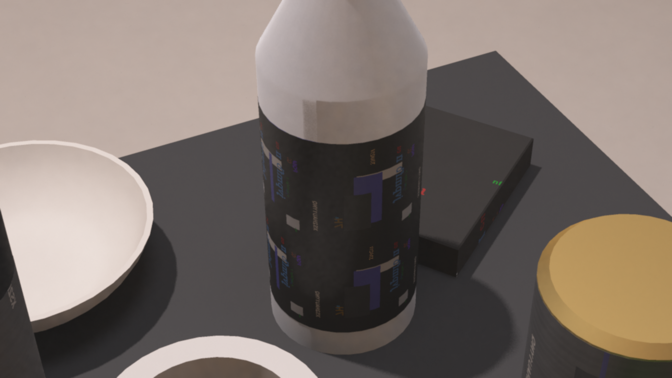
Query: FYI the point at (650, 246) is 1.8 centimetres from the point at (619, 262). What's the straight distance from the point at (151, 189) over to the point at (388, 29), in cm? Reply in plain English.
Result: I get 27 centimetres.
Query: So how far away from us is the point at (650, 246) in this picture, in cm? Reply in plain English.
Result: It's 50 centimetres away.
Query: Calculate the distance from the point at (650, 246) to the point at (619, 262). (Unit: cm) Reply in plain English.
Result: You said it's 1.8 centimetres.
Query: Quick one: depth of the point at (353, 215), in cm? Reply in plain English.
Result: 56.1 centimetres from the camera.
